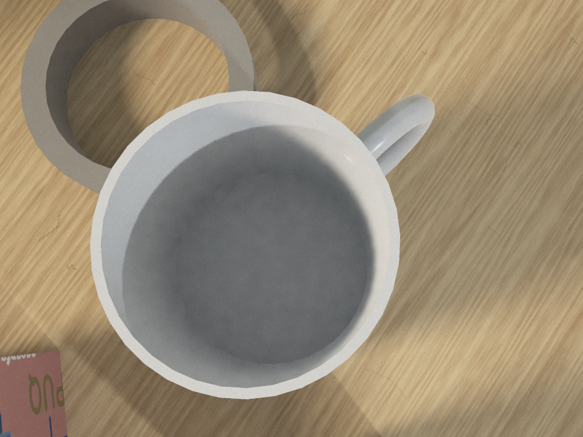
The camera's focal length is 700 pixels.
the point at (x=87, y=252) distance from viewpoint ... 30.9 centimetres
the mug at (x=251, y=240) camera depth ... 30.3 centimetres
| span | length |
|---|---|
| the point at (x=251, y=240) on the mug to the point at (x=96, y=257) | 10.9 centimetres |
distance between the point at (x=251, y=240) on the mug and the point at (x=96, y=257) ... 10.9 centimetres
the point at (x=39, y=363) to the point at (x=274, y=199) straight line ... 11.5 centimetres
